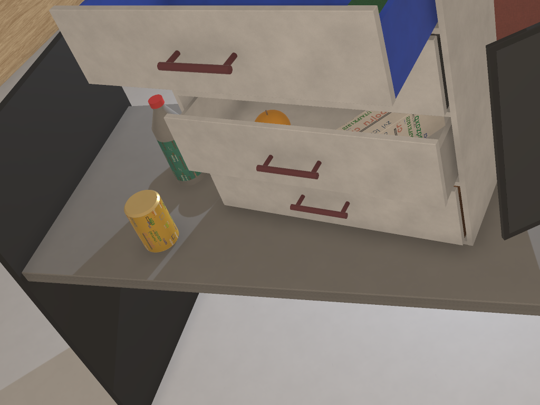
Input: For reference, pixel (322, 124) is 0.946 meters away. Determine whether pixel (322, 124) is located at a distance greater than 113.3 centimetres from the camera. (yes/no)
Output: no
